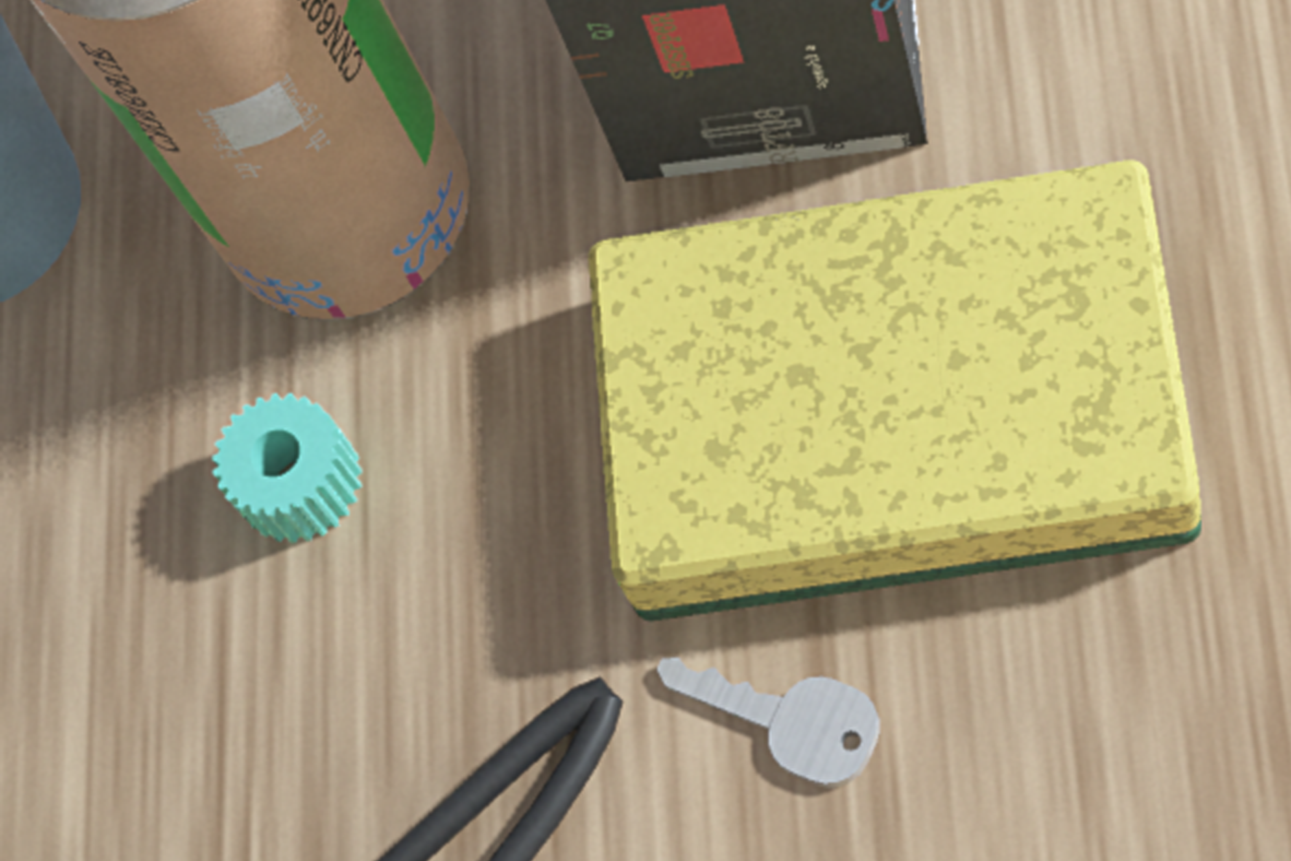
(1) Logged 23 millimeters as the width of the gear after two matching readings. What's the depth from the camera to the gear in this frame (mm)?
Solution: around 584 millimeters
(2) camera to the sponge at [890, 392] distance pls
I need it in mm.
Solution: around 557 millimeters
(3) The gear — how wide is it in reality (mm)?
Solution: 23 millimeters
